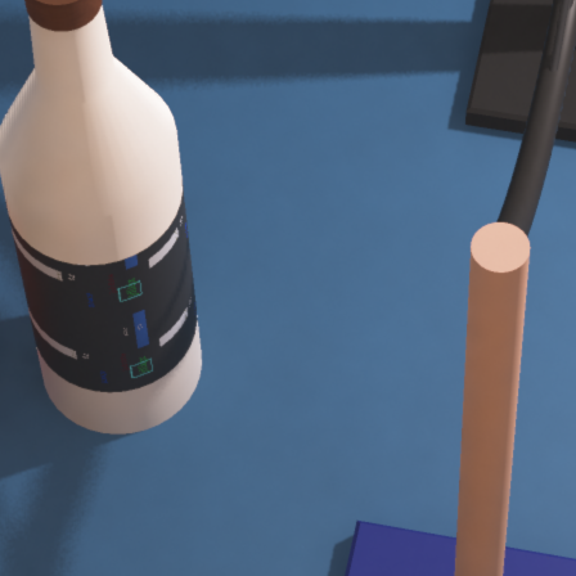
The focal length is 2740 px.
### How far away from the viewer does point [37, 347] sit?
About 49.8 in

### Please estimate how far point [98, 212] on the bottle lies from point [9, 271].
About 8.6 in

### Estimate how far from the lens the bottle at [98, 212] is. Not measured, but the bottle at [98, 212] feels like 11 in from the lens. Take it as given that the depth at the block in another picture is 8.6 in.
About 44.5 in

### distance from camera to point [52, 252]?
About 45.7 in

